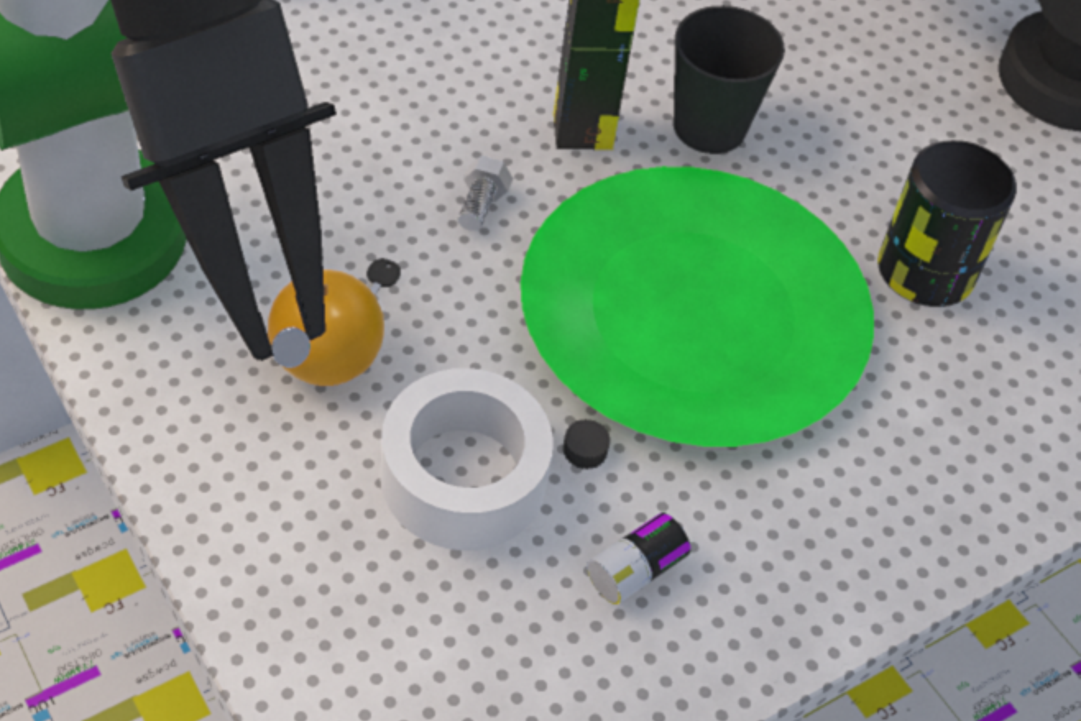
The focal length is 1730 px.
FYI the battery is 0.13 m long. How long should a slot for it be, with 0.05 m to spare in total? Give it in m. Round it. That comes to 0.18 m.
